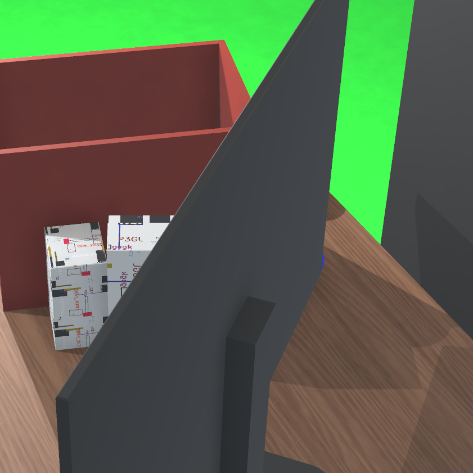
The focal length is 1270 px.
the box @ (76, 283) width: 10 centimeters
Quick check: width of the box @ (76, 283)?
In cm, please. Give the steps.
Real size ≈ 10.0 cm (from the question)
No estimate is needed, so the answer is 10.0 cm.
